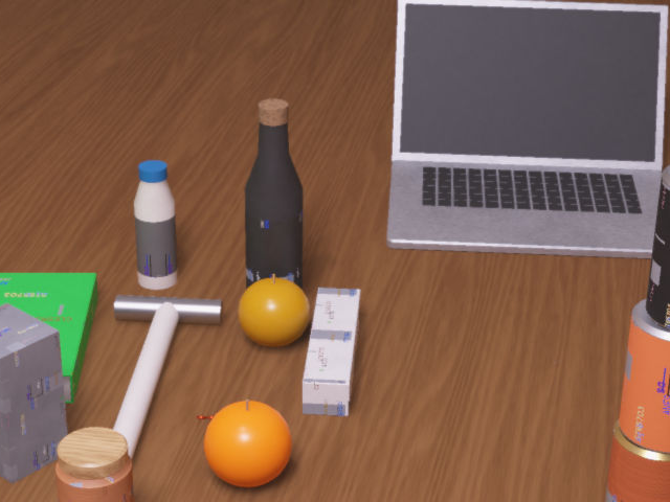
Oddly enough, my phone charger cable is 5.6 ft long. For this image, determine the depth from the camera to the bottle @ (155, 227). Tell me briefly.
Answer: It's 5.4 ft away.
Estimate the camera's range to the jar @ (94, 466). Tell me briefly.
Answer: That's 3.9 ft.
